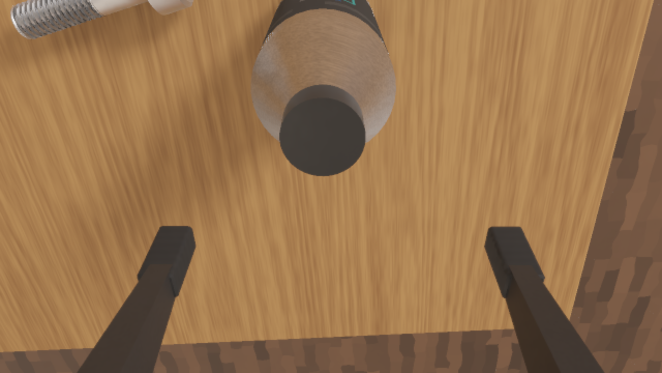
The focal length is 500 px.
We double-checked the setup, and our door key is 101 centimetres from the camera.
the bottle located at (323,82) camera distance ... 18 centimetres
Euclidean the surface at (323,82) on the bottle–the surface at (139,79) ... 18 centimetres
